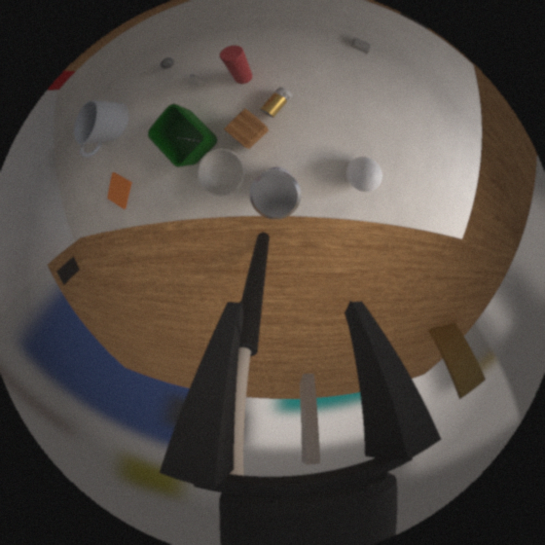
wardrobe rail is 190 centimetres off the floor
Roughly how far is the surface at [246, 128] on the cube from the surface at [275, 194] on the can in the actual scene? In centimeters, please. 13 centimeters
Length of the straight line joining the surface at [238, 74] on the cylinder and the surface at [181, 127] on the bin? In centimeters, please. 13.5 centimeters
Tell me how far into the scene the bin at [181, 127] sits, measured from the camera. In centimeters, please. 21.3 centimeters
